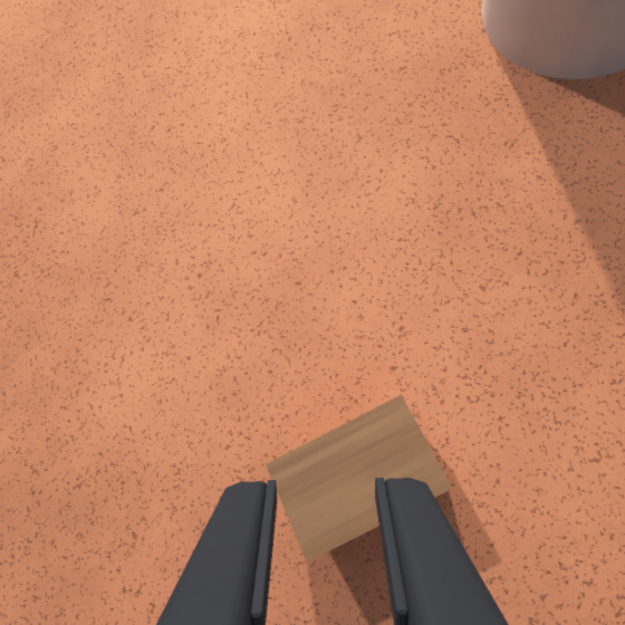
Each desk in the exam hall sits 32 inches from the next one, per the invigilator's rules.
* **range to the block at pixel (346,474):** 6 inches.
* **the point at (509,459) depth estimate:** 7 inches.
